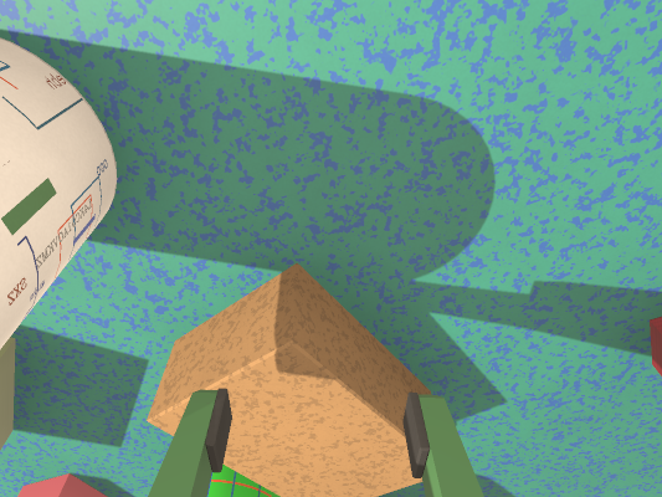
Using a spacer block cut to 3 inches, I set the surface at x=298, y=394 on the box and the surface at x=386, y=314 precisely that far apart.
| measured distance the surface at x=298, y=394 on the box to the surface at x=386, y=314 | 3 inches |
